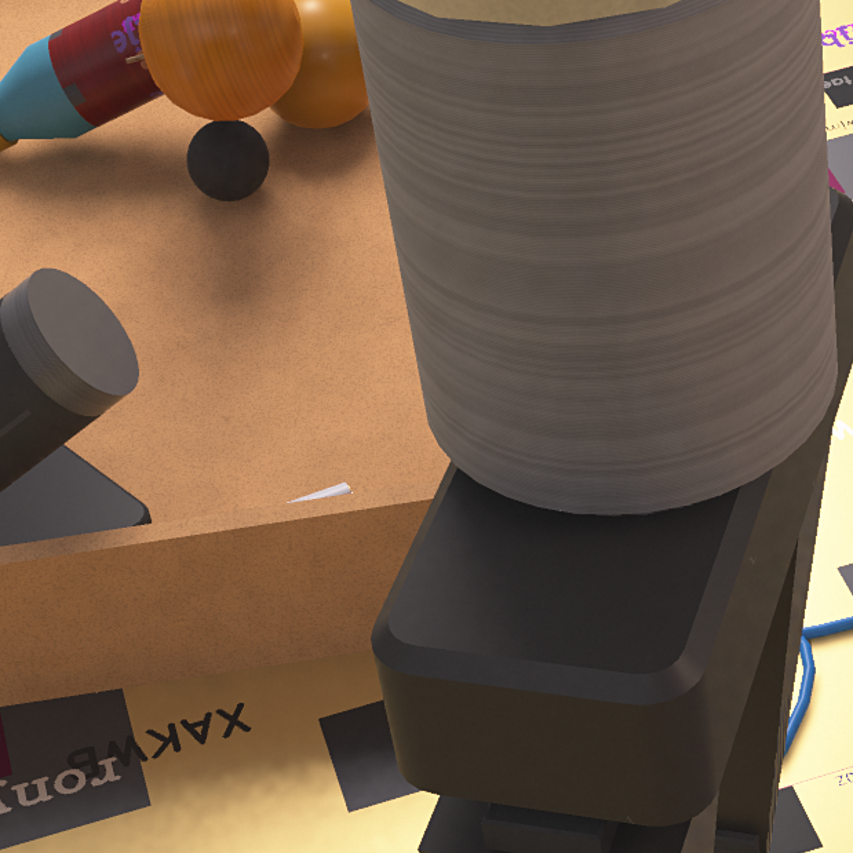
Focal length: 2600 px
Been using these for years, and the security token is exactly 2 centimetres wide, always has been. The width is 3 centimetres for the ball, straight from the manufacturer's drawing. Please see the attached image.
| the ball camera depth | 96 centimetres |
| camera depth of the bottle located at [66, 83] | 98 centimetres |
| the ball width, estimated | 3 centimetres |
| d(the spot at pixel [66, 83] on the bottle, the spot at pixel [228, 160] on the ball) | 7 centimetres |
